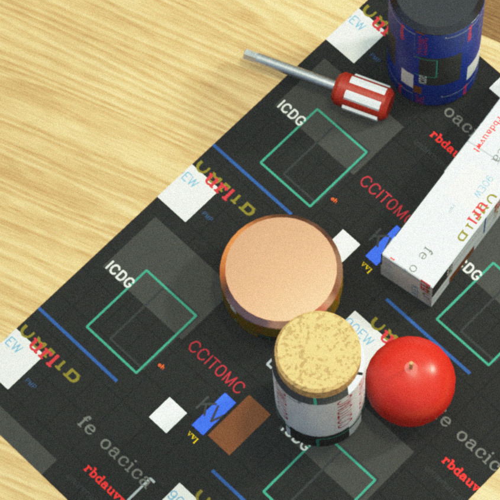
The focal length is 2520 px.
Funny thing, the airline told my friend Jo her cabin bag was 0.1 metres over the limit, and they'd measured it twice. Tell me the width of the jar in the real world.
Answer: About 0.06 metres.
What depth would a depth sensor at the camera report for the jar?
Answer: Around 1.62 metres.
